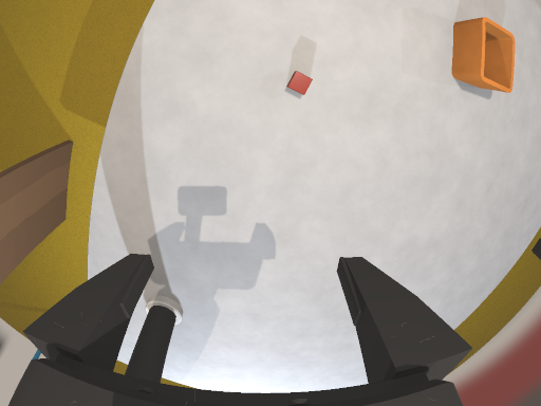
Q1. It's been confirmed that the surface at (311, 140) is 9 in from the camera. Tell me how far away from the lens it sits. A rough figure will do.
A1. 9 in

